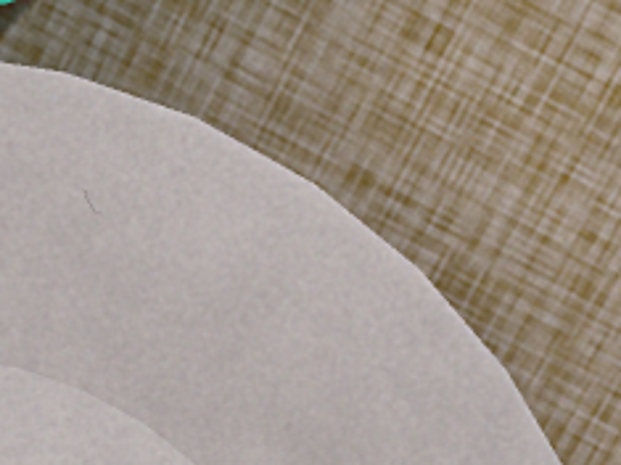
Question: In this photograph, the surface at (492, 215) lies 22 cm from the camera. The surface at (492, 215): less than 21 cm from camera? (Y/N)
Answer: N

